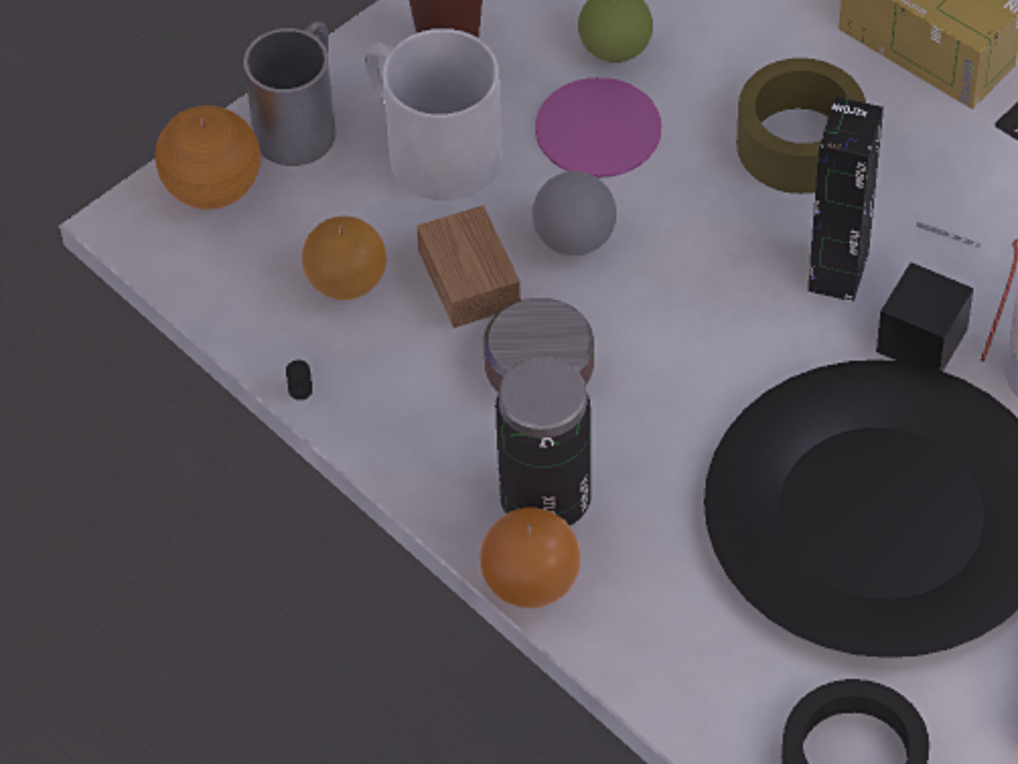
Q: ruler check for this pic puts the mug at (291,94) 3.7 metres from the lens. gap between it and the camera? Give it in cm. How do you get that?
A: Depth ≈ 370.0 cm (as stated)
There's nothing to calculate: the depth is 370.0 cm.
